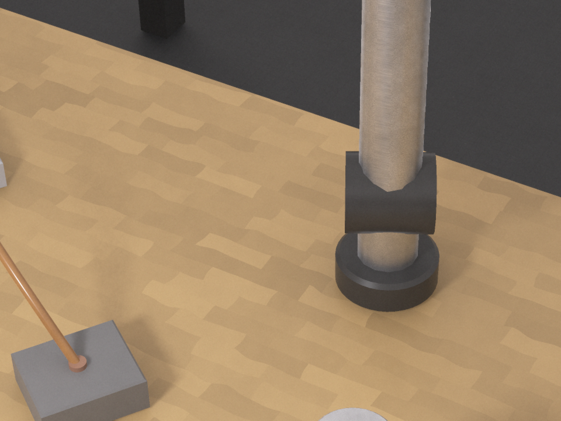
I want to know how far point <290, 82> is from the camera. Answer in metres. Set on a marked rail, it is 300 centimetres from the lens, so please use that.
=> 3 m
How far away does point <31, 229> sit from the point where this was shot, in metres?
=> Around 1.51 m
